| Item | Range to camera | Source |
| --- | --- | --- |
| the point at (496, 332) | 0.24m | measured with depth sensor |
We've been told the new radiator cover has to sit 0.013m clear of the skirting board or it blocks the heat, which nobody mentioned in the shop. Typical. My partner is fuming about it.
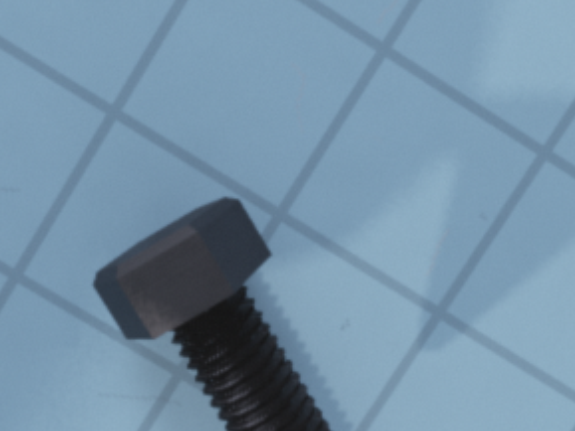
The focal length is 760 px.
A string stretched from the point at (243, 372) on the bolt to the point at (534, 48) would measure 0.13m.
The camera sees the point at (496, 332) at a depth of 0.24m.
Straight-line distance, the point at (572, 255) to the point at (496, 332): 0.03m.
